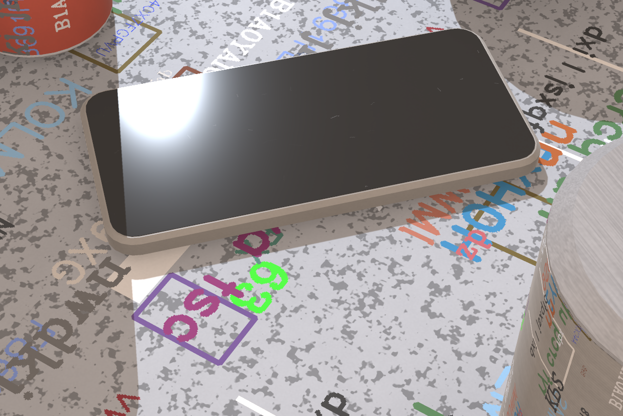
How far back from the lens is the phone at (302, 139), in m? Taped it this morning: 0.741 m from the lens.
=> 0.741 m.
